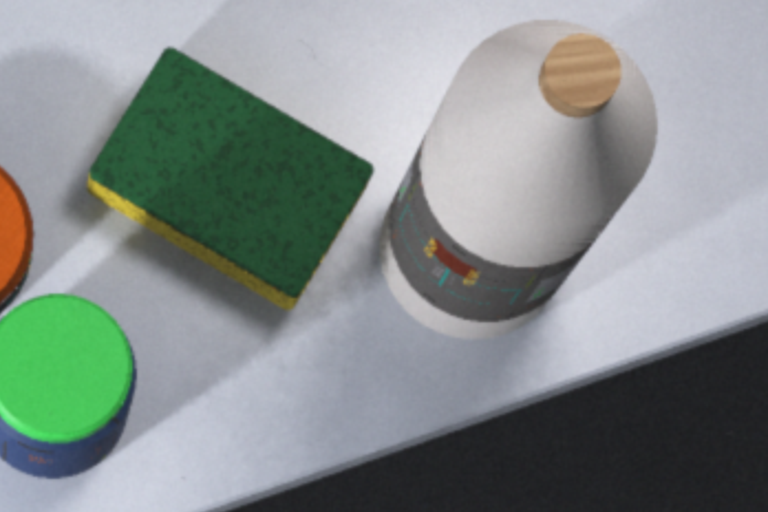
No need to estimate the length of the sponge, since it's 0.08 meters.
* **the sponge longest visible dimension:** 0.08 meters
